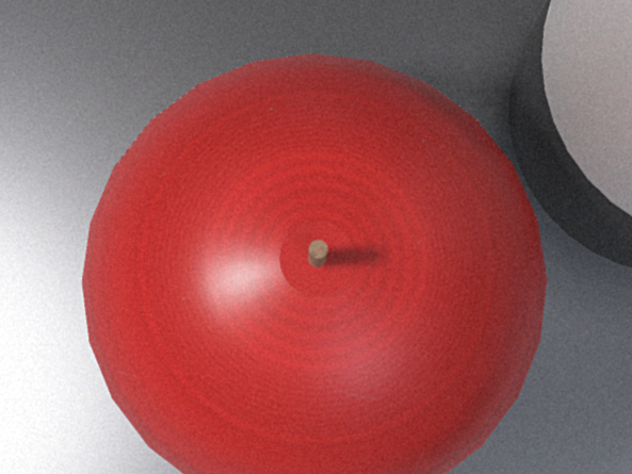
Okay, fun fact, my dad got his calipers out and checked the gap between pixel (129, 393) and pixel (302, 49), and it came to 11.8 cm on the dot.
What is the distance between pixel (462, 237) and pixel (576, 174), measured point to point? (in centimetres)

5.2

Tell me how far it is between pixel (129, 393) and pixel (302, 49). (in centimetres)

11.8

